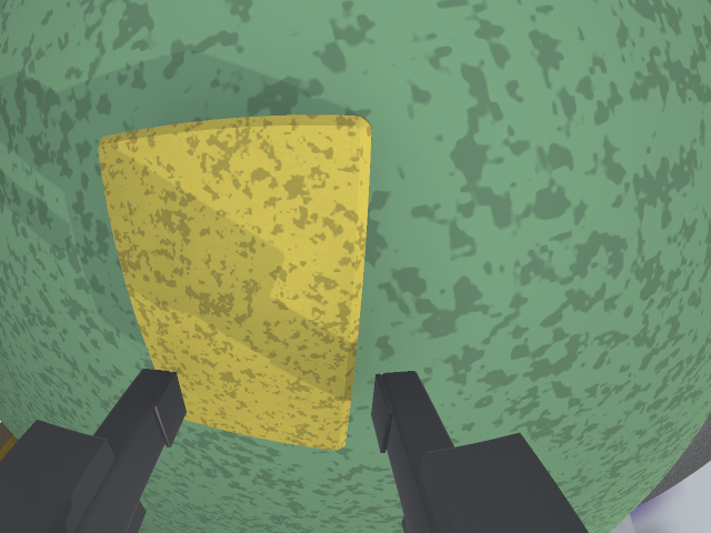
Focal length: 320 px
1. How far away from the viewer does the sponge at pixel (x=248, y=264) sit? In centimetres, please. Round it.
7
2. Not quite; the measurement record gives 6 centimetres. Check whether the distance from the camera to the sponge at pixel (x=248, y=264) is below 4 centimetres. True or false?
false
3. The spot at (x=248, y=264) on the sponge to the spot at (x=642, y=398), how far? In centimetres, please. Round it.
18
